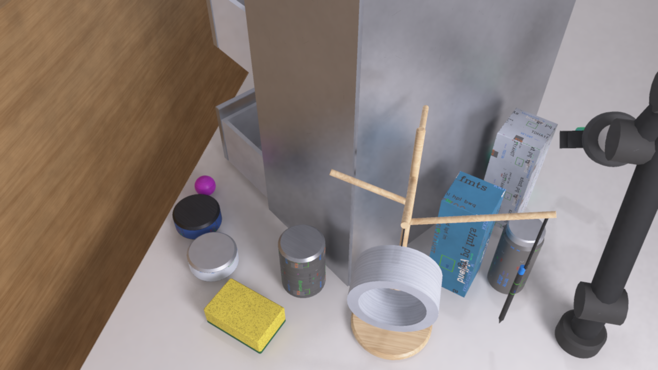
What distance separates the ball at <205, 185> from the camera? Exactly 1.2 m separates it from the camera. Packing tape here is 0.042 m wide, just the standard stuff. 1.2 m
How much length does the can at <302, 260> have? Approximately 0.136 m
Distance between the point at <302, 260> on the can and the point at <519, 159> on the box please Approximately 0.42 m
